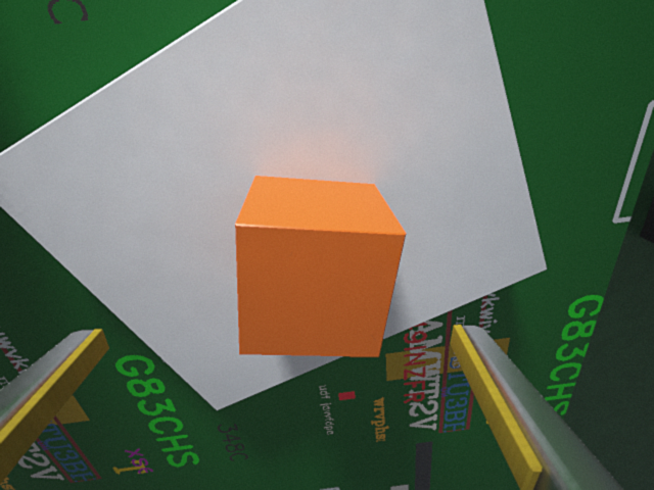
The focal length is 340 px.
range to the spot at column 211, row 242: 0.15 m.
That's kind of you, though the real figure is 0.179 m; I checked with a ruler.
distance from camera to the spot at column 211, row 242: 0.179 m.
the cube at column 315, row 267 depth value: 0.122 m.
